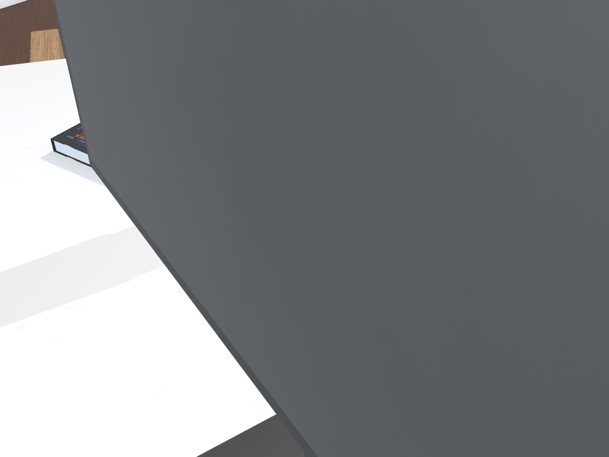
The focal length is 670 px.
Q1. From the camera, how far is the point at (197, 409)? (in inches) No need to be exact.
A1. About 19 in.

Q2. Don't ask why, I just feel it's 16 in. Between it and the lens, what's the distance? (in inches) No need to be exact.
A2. Somewhere near 19 in.

